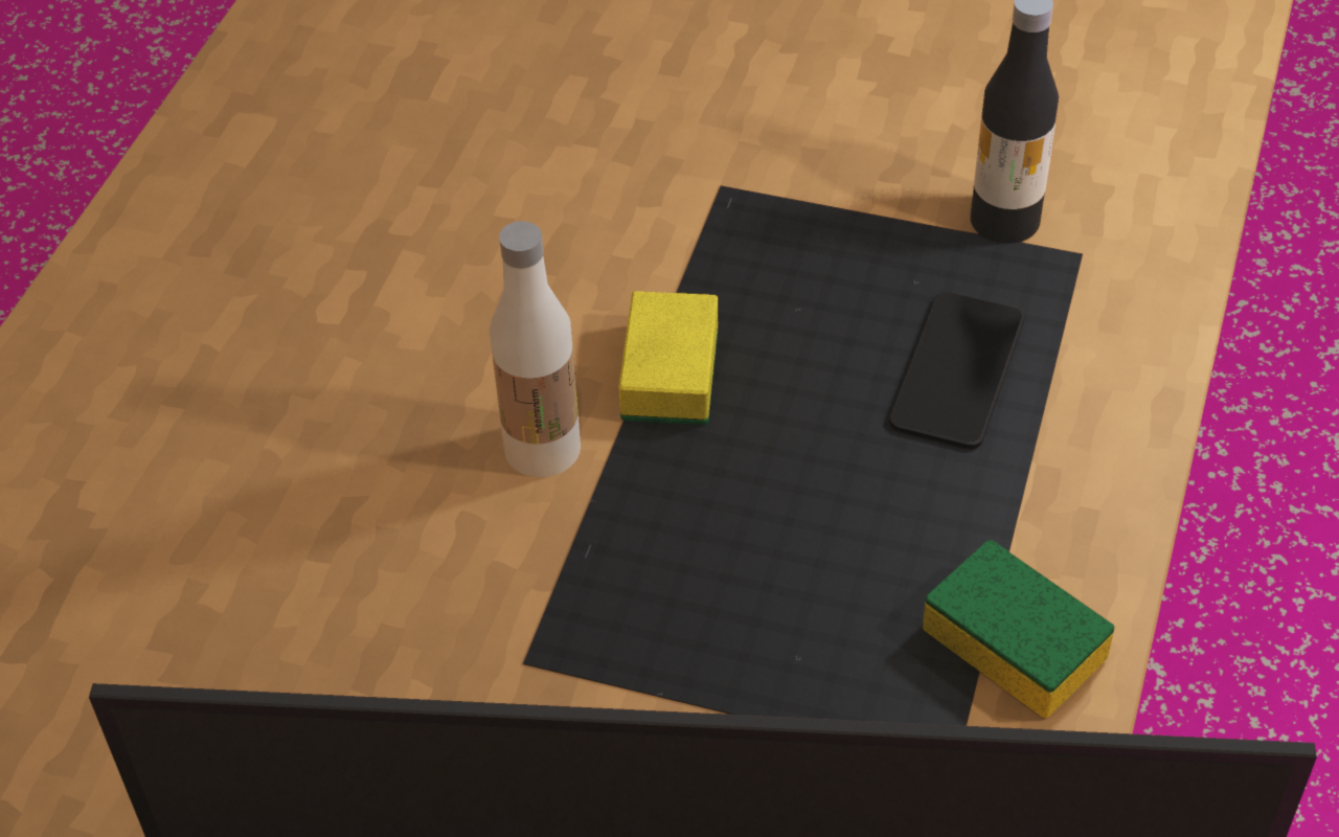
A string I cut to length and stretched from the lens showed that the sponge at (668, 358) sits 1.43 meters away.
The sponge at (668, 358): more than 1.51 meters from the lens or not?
No.
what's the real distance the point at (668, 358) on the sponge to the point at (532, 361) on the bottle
About 0.13 meters.
